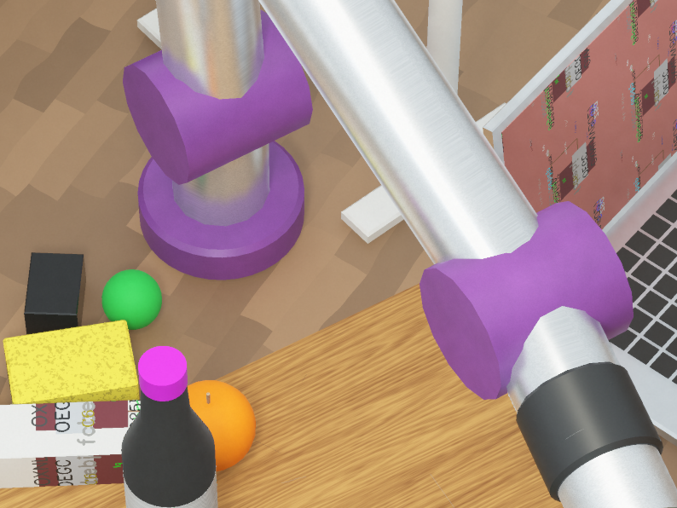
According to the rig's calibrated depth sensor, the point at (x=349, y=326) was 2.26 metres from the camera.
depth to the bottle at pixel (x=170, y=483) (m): 2.01
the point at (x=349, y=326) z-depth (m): 2.26
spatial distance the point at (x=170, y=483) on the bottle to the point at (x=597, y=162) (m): 0.42
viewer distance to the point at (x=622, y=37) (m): 2.18
